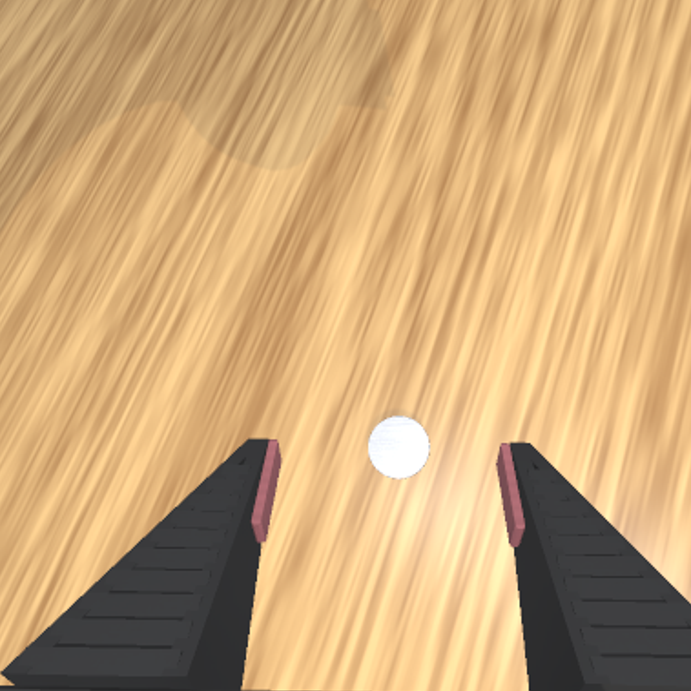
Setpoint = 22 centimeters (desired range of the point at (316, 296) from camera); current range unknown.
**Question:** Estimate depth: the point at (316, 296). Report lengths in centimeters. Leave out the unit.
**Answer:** 25.3

